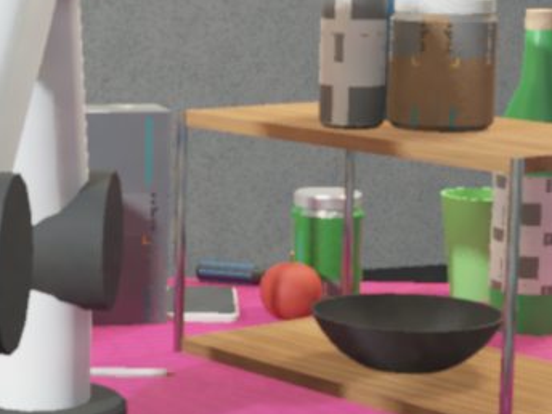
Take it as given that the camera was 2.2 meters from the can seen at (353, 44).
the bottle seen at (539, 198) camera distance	2.6 meters
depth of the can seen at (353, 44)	2.2 meters
